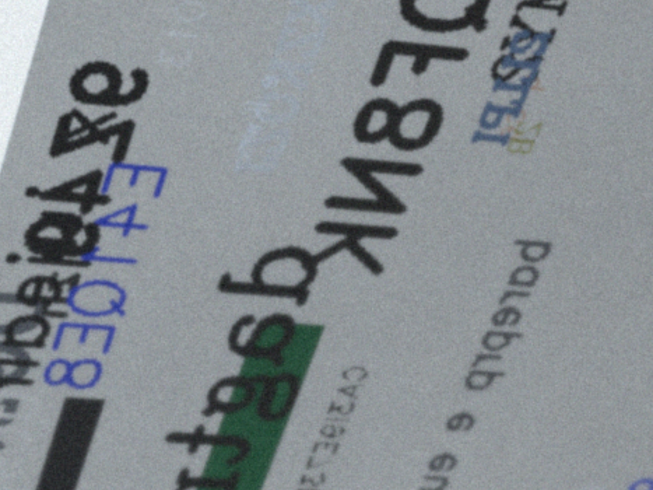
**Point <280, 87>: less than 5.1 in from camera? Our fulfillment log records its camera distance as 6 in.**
no

